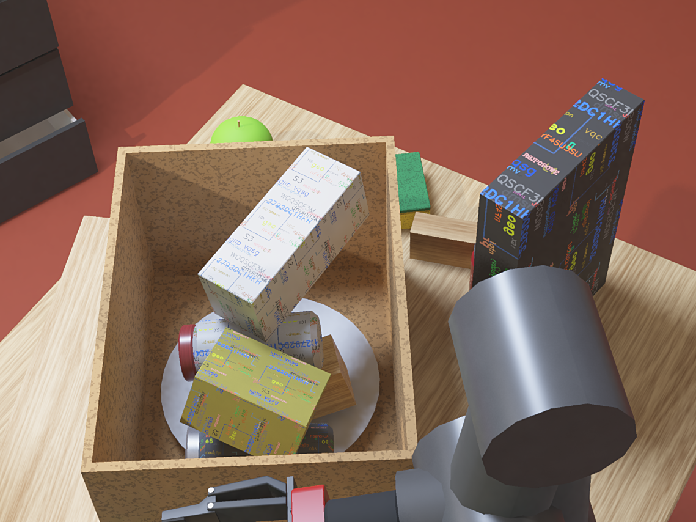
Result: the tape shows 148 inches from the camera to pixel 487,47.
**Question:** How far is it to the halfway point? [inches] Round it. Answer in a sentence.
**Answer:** It works out to 74 inches.

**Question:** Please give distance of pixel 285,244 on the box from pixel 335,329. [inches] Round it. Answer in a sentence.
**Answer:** The straight-line distance between pixel 285,244 on the box and pixel 335,329 is 12 inches.

